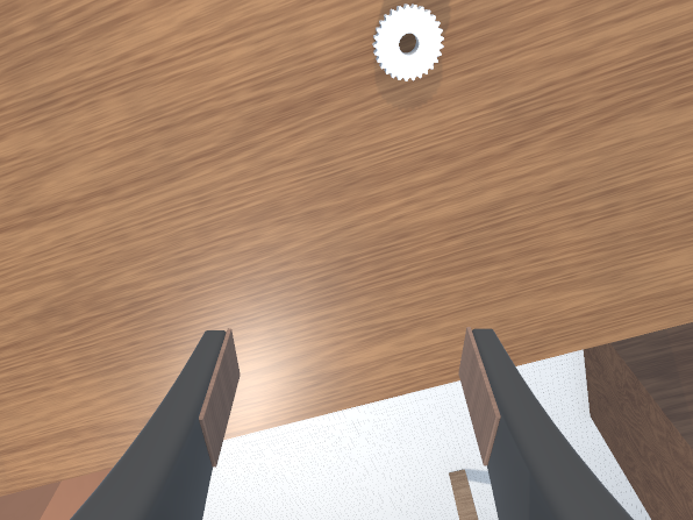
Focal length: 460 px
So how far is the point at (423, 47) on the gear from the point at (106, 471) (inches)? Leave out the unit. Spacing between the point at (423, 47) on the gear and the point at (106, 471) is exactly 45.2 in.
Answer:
45.2
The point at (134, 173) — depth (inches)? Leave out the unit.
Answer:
10.7
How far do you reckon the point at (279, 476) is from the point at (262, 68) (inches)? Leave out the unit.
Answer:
49.8
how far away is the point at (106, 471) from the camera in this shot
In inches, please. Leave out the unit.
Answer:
40.7
